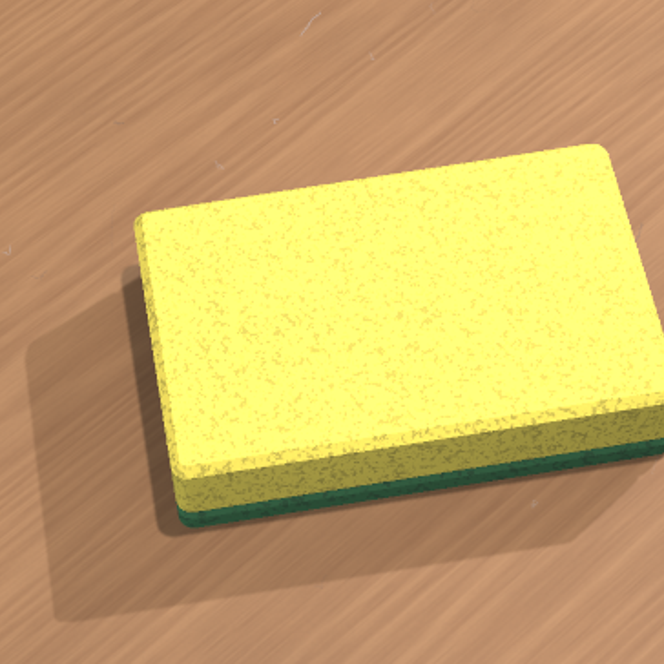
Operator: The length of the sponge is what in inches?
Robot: 4.2 inches
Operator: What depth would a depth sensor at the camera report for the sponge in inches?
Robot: 20.5 inches
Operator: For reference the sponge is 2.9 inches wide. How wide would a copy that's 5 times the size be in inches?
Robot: 14.5 inches
